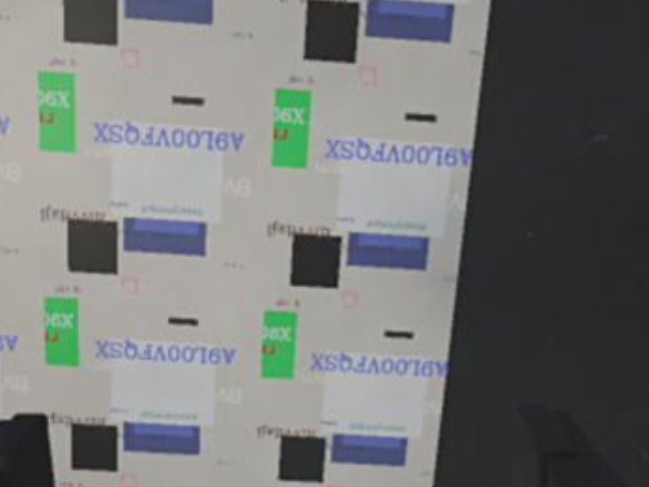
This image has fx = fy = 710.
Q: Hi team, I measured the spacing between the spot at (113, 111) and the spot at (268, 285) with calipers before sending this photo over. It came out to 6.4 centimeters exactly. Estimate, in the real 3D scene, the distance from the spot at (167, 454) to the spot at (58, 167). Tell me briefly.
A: Straight line: 9.1 centimeters.
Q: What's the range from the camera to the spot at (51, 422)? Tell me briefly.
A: Depth: 21.5 centimeters.
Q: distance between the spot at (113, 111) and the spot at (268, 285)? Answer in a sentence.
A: It comes to 6.4 centimeters.
